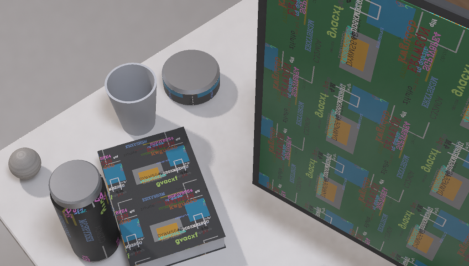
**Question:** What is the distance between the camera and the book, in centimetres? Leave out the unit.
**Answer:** 89.9

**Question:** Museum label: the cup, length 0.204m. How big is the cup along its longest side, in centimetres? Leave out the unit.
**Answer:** 20.4

